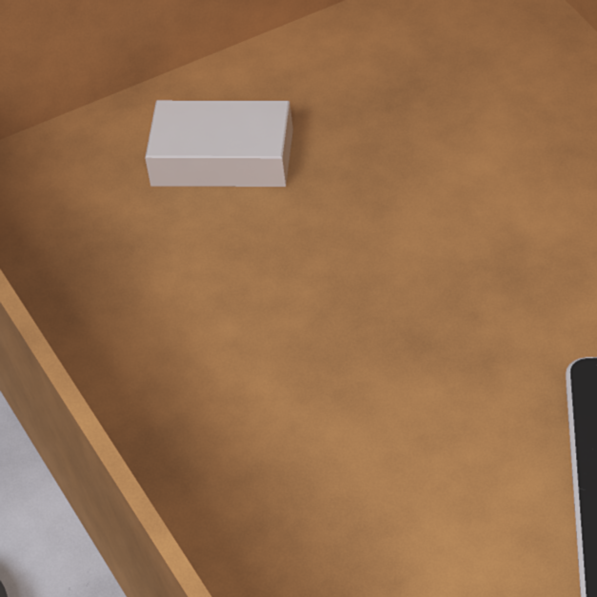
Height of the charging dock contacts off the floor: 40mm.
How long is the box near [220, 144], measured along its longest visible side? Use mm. 75
